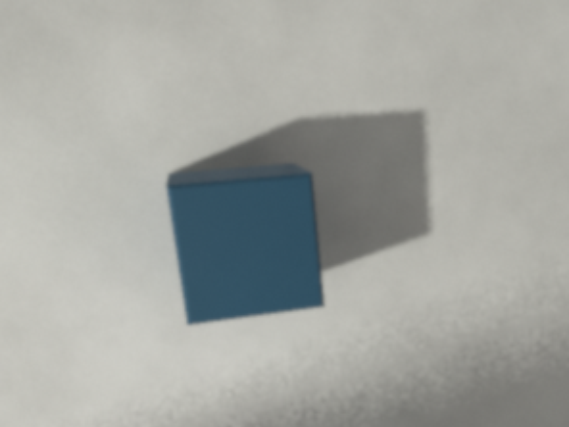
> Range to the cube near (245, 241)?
About 0.194 m.
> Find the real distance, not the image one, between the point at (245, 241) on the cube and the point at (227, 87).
About 0.054 m.
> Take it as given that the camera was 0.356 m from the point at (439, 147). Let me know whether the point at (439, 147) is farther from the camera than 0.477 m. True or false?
False.
